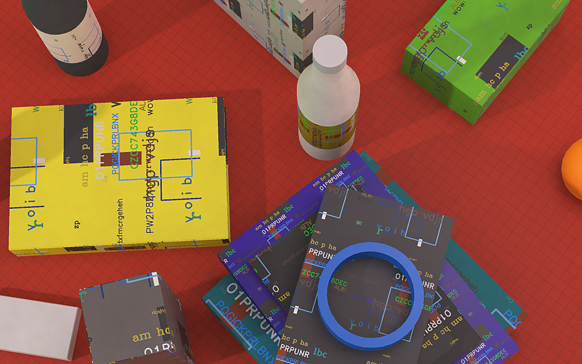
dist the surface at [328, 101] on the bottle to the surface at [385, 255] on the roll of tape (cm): 15.2
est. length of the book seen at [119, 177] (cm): 22.5
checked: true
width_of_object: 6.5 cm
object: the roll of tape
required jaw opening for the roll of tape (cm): 6.5
